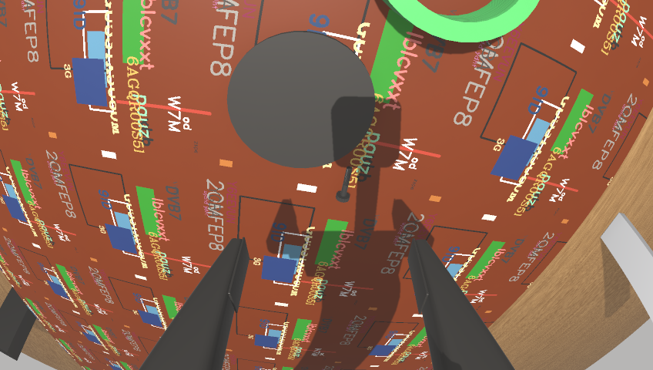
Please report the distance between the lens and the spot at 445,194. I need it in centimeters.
23.2
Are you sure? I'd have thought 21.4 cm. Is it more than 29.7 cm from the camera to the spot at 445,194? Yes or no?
No.
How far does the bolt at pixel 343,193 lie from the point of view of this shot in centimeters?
22.1
